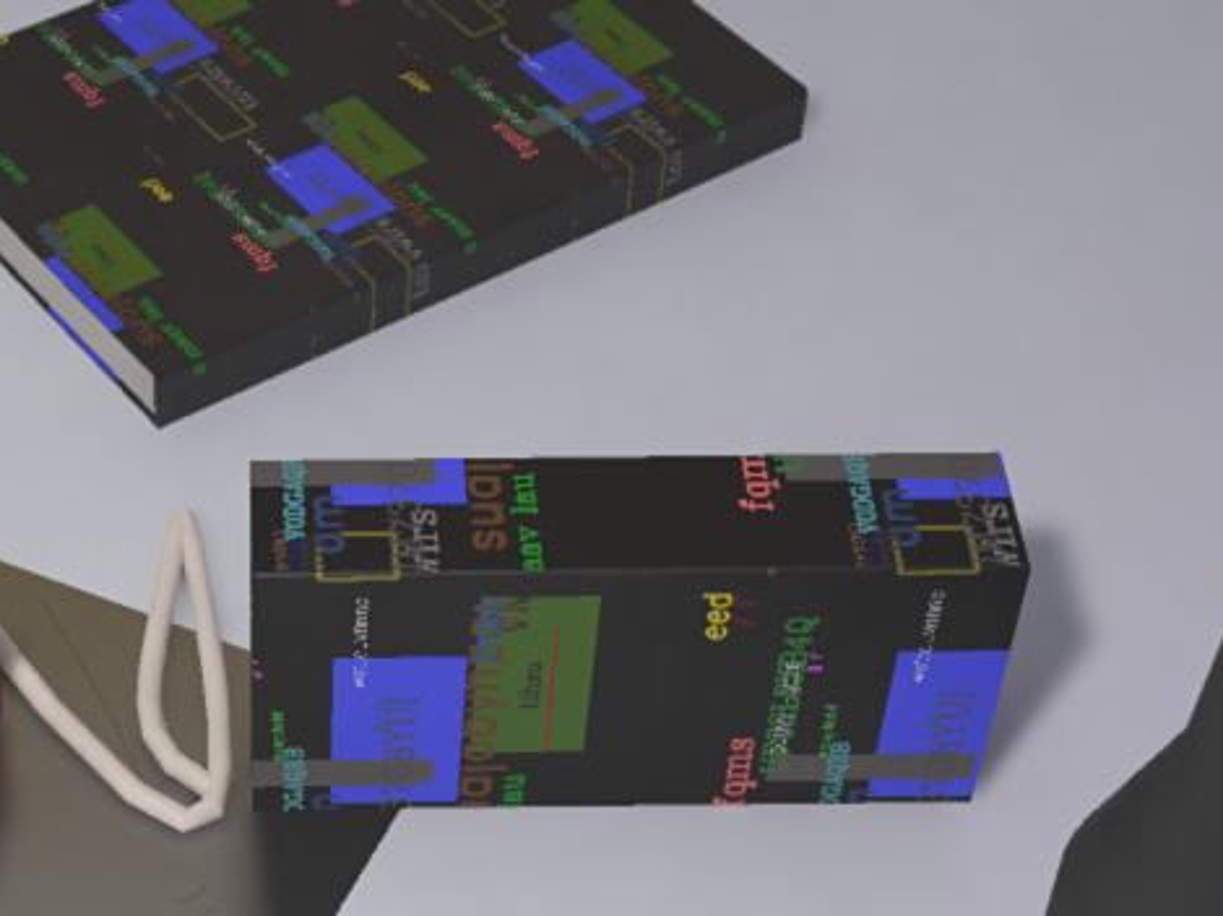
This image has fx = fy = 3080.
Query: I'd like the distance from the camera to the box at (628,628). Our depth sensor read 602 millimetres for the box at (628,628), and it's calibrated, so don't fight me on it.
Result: It's 602 millimetres, as stated.
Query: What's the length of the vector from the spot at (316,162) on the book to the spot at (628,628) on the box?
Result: I get 209 millimetres.
